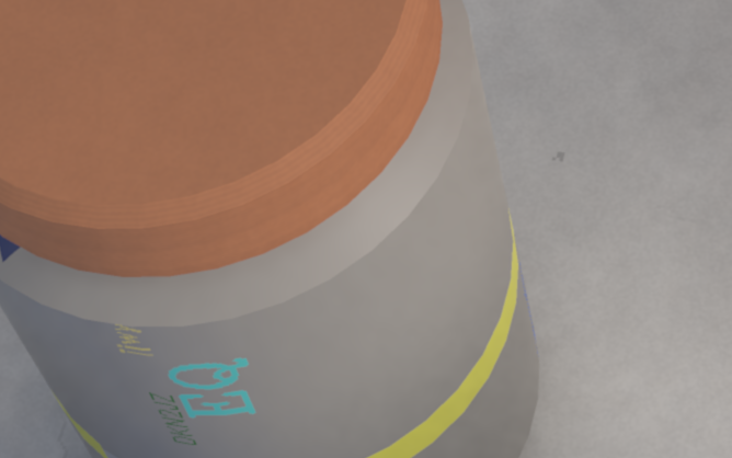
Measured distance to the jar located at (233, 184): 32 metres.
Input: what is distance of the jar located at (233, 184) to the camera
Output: 32 metres can't be right. It looks like about 0.254 metres.
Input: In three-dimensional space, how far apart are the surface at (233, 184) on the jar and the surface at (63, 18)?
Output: approx. 0.035 metres
